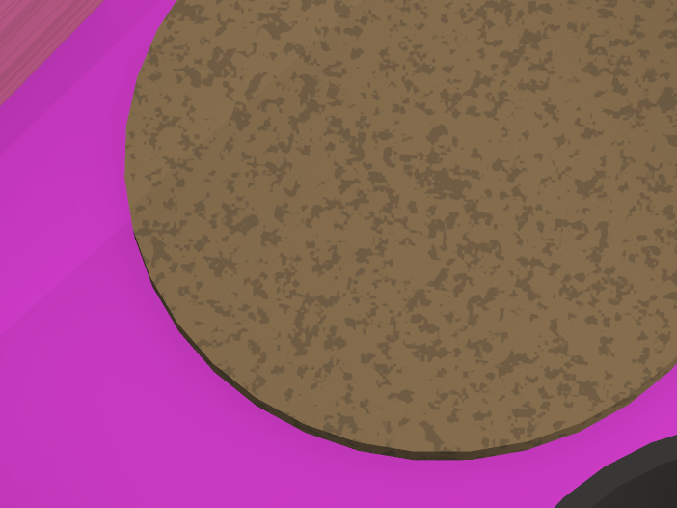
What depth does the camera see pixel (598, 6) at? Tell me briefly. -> Somewhere near 0.594 m.
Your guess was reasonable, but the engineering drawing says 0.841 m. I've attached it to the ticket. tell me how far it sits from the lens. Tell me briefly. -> Based on your figure, 0.841 m.
